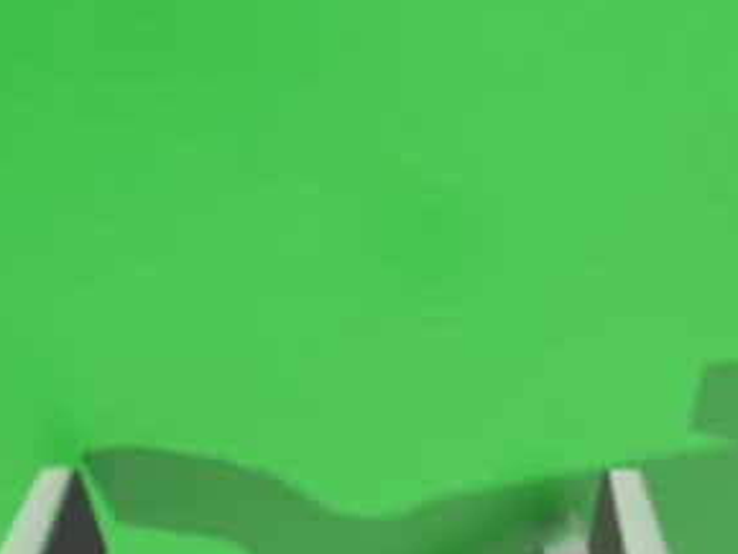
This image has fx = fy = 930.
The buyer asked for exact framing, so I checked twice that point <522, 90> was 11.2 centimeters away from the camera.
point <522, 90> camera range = 11.2 centimeters
